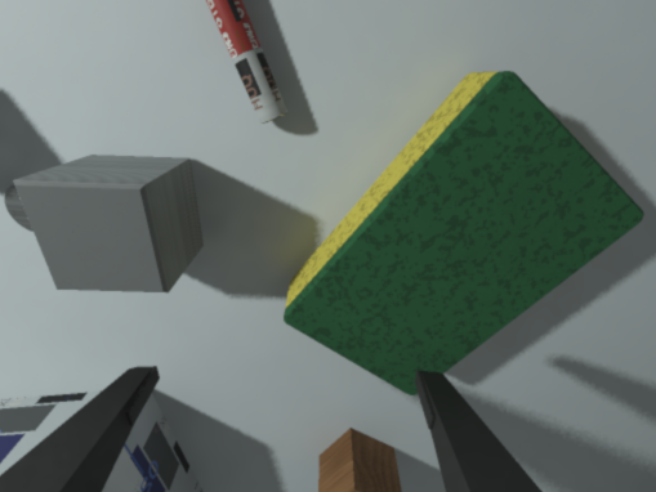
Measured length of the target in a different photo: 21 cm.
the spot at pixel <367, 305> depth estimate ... 12.9 cm
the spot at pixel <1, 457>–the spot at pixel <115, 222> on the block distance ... 15.5 cm
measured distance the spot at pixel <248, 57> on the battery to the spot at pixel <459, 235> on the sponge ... 9.2 cm
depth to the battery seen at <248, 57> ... 10.7 cm
